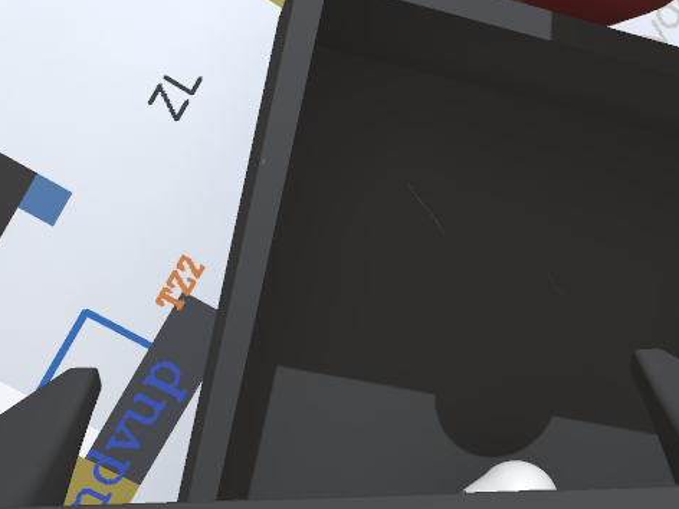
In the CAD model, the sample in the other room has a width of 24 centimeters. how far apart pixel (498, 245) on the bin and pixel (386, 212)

~3.3 centimeters

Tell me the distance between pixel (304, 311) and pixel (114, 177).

~6 centimeters

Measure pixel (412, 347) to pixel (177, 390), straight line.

~6.5 centimeters

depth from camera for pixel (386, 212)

~22.3 centimeters

